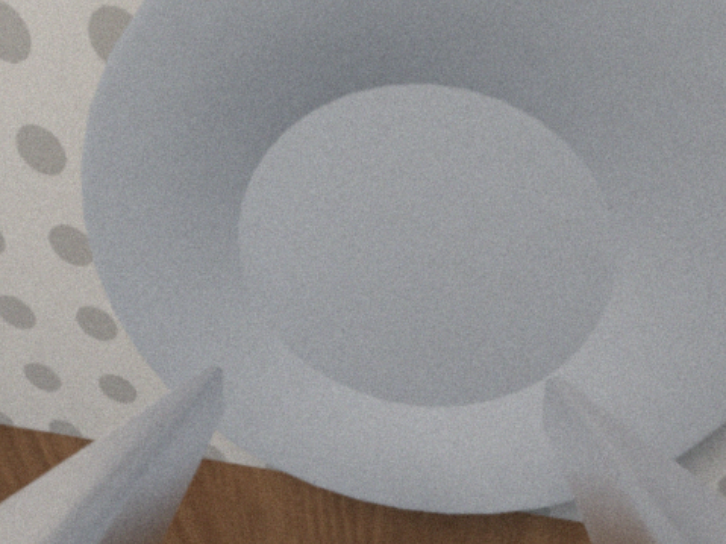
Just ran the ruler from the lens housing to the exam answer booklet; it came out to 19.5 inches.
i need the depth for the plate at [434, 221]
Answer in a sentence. The camera sees the plate at [434, 221] at a depth of 6.5 inches.
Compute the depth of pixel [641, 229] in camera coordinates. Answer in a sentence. In camera coordinates, pixel [641, 229] has a depth of 5.9 inches.
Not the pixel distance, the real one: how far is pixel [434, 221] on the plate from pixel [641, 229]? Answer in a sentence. Taking depth into account, pixel [434, 221] on the plate and pixel [641, 229] are 2.2 inches apart.
